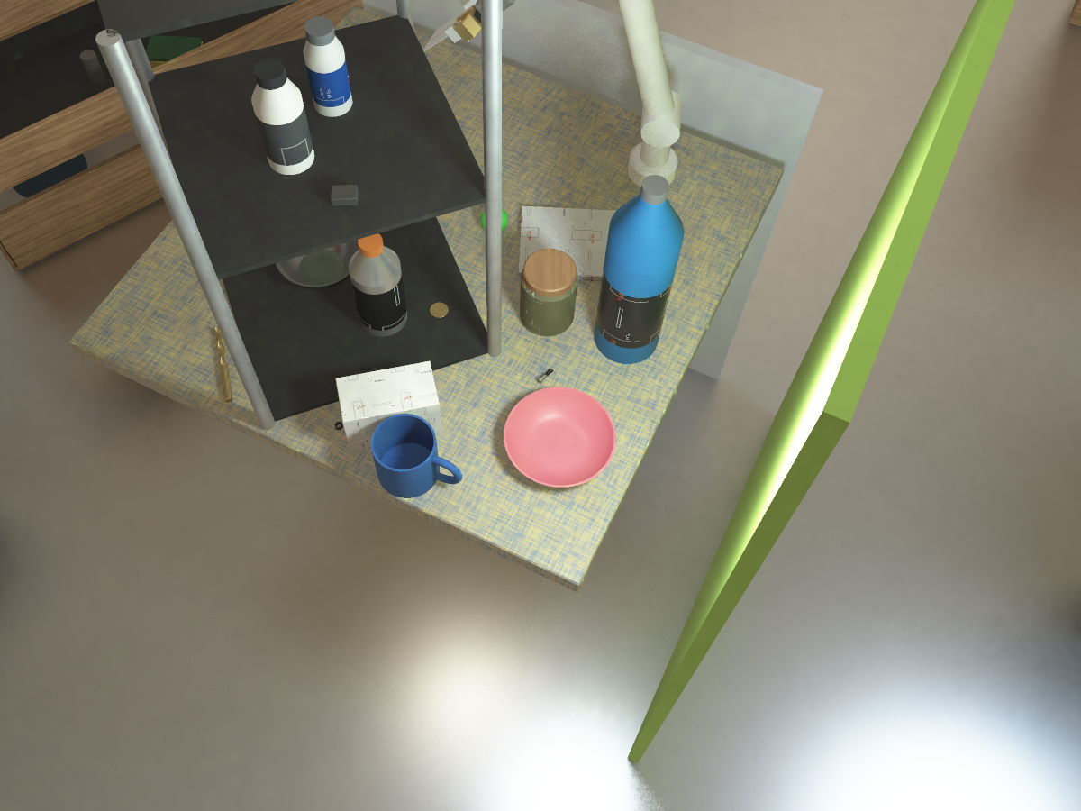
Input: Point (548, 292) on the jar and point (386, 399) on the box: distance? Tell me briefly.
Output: That's roughly 24.6 cm.
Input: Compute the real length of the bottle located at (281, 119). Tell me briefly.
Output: That's around 12.9 cm.
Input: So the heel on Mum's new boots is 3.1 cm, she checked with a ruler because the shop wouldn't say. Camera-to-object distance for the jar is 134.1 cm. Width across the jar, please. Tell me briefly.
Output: 7.1 cm
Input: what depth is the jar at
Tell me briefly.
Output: From what you told me, 134.1 cm.
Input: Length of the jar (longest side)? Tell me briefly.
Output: 11.9 cm.
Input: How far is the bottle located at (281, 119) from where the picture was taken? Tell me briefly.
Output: 107.2 cm from the camera.
